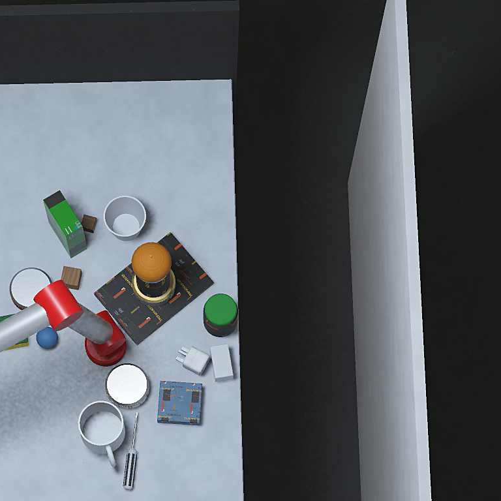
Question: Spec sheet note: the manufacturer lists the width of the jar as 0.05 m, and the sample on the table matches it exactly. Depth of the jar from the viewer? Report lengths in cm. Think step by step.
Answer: True span ≈ 5.0 cm (your figure)
Edges: (203, 315), (237, 315)
Apparent span = 237 - 203 = 34 px
Focal length ≈ 2190 px
Distance from the camera = focal length · true span / apparent span = 2190 · 5.0 / 34 = 322.1 cm
